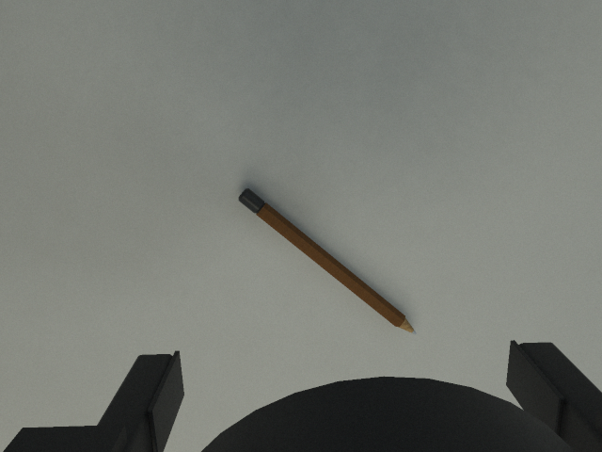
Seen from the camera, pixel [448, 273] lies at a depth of 23.9 cm.
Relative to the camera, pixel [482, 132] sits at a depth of 22.2 cm.
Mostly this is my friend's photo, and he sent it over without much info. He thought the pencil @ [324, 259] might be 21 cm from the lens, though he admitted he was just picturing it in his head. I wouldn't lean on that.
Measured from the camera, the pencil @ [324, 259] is 22.7 cm away.
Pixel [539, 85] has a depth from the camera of 21.8 cm.
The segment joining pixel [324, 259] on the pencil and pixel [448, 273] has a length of 6.5 cm.
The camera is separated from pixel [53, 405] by 24.8 cm.
